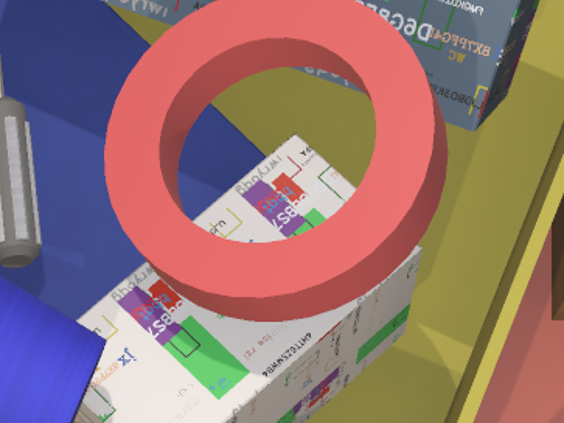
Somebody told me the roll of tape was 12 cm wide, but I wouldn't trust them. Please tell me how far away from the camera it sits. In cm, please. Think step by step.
Physical size ≈ 11.4 cm
Endpoints: (125, 229), (427, 79)
Size in the image = √((427 − 125)² + (229 − 79)²) = 337 px
Focal length ≈ 3050 px
Depth = focal length × physical size / size in the image = 3050 × 11.4 / 337 = 103.2 cm
